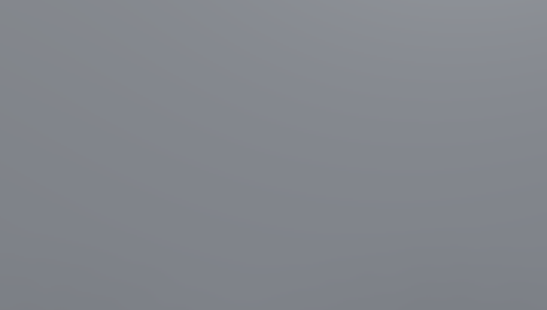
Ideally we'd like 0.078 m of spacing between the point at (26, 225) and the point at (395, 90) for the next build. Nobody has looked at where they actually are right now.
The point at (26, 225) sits 0.161 m from the camera.
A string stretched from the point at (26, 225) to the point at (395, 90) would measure 0.07 m.
